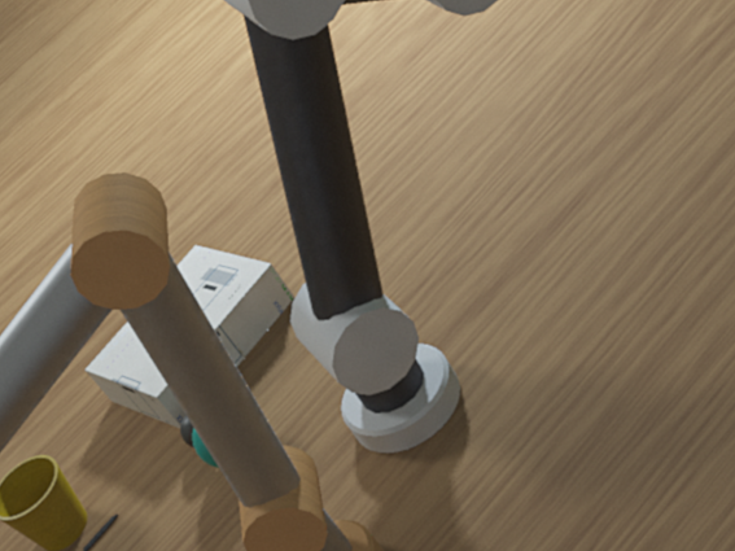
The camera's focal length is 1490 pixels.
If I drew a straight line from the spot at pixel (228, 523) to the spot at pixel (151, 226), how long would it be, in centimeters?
51.4
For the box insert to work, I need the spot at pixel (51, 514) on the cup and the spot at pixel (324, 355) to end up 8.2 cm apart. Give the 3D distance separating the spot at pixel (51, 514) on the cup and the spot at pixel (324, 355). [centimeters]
39
